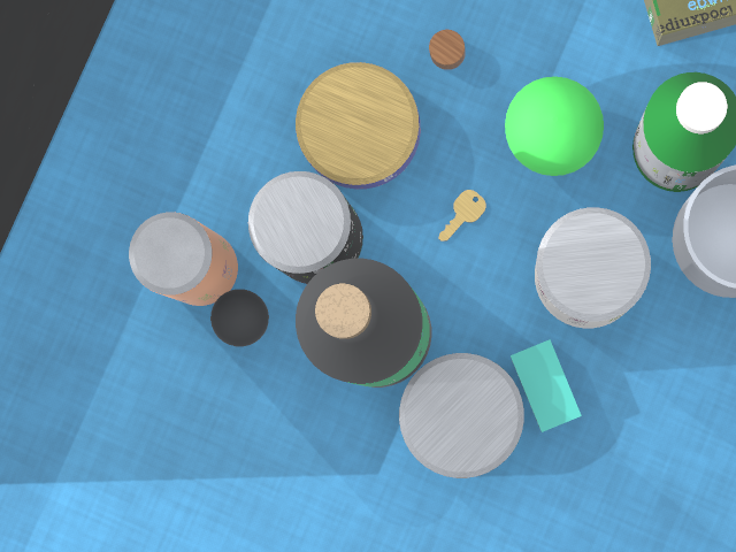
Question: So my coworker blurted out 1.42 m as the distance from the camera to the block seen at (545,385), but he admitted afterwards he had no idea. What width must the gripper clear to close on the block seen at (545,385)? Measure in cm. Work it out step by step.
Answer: Distance from the camera ≈ 141.3 cm
Edges: (525, 394), (565, 377)
Apparent span = √((565 - 525)² + (394 - 377)²) = 43 px
Focal length ≈ 2060 px
Actual span = distance from the camera · apparent span / focal length = 141.3 · 43 / 2060 = 2.9 cm
